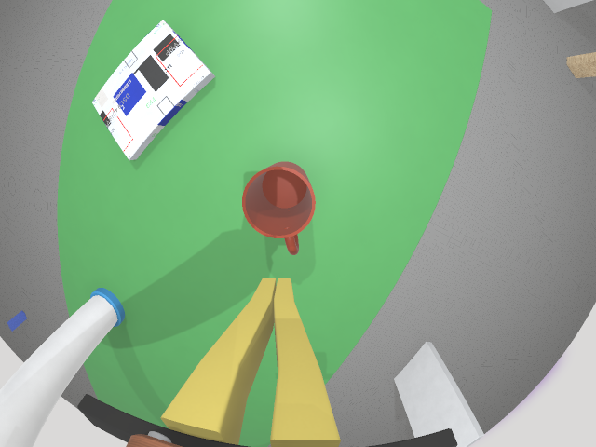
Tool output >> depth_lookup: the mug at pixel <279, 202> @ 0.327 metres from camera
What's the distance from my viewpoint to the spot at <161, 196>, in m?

The camera sees the spot at <161, 196> at a depth of 0.327 metres.

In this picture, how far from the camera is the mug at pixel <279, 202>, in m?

The camera is separated from the mug at pixel <279, 202> by 0.327 metres.

